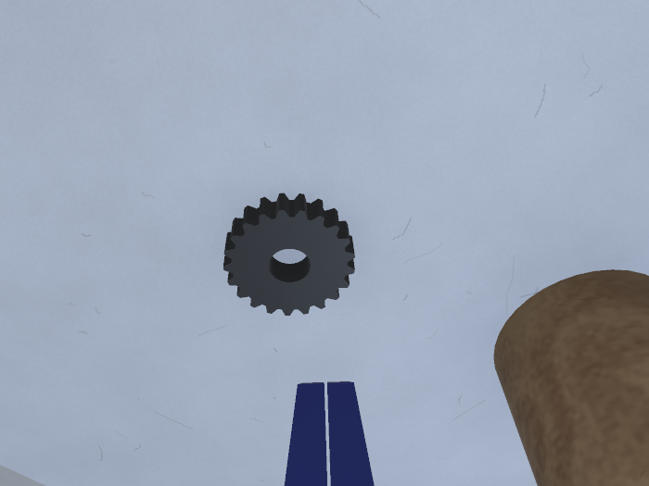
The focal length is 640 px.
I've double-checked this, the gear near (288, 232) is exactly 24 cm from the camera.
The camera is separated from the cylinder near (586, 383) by 23 cm.
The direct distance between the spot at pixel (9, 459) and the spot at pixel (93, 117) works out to 20 cm.
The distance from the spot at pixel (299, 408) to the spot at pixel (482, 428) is 18 cm.
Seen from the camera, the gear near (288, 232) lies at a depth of 24 cm.
